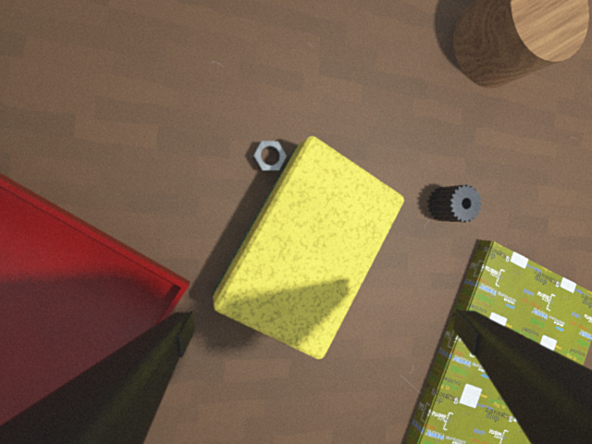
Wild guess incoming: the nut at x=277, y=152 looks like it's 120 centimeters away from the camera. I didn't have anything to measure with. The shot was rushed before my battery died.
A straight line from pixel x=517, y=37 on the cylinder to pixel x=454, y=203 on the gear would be 9.8 centimeters long.
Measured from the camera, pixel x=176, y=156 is 18.2 centimeters away.
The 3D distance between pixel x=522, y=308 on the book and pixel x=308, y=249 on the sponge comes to 17.2 centimeters.
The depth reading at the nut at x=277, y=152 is 19.1 centimeters.
